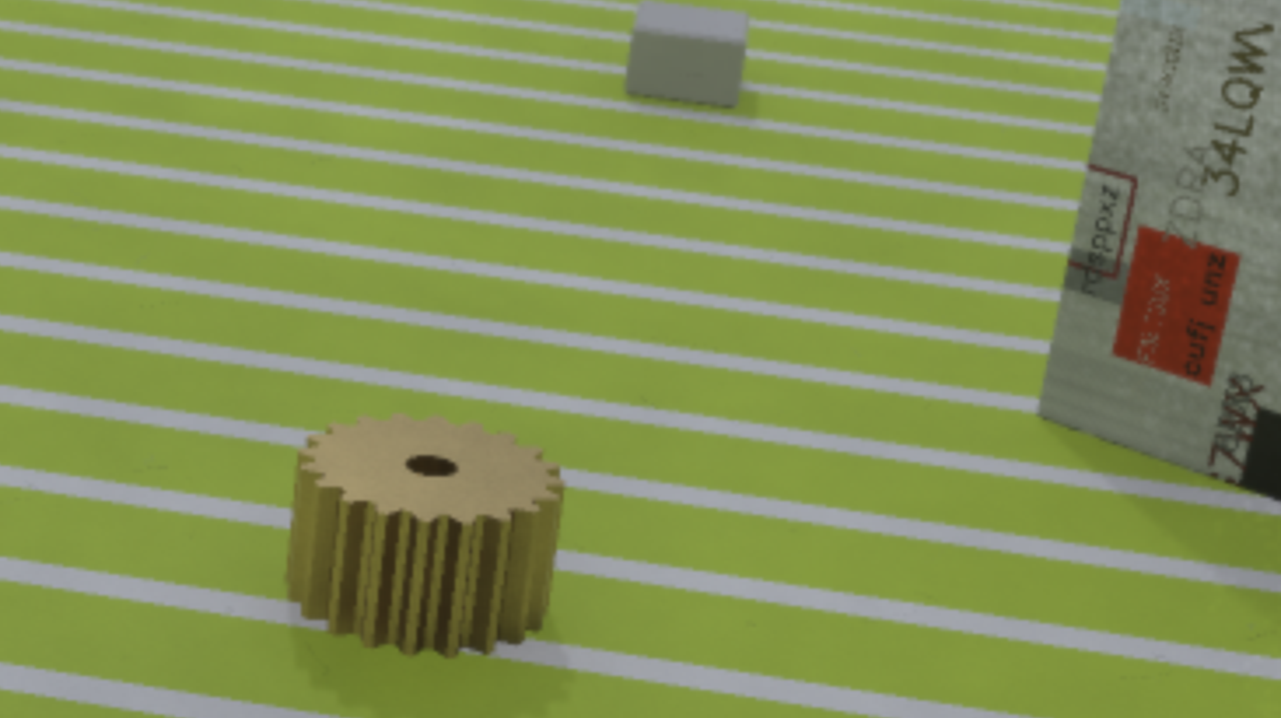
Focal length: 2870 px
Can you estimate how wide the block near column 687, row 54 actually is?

24 mm.

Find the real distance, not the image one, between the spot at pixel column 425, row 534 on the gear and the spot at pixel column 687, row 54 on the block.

277 mm.

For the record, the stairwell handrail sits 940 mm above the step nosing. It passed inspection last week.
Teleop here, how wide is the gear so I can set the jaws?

34 mm.

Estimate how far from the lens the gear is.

359 mm.

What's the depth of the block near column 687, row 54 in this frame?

610 mm.

